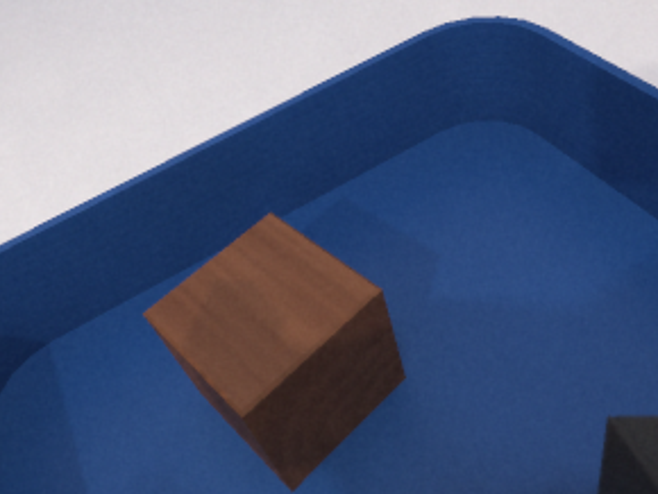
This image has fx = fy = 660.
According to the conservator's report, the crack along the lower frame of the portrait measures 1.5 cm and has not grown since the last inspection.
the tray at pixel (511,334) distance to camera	19.1 cm
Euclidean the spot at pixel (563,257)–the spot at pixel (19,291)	17.1 cm
